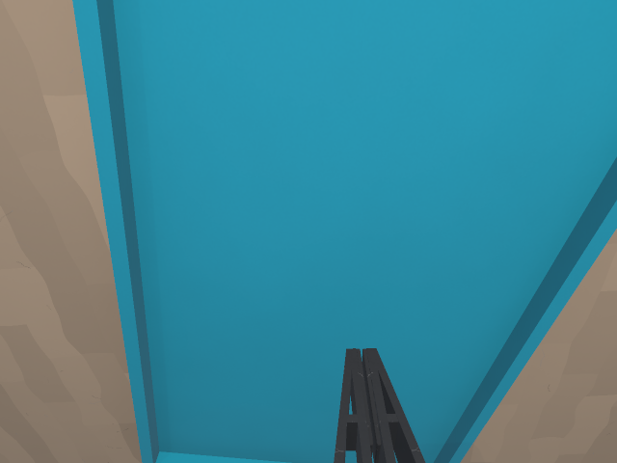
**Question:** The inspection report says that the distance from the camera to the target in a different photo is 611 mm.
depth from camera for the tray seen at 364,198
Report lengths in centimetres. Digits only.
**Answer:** 11.5

